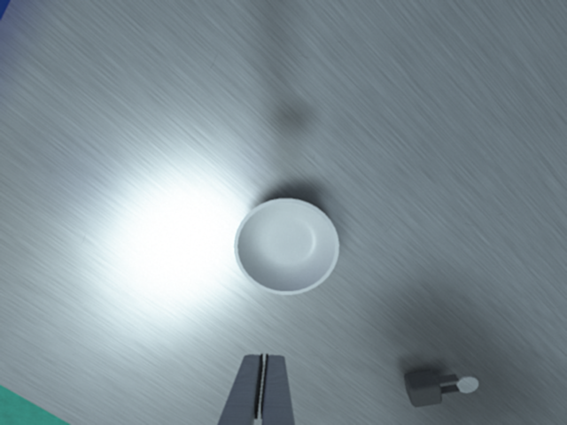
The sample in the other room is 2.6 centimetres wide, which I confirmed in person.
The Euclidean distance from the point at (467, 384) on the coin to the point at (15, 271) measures 42 centimetres.
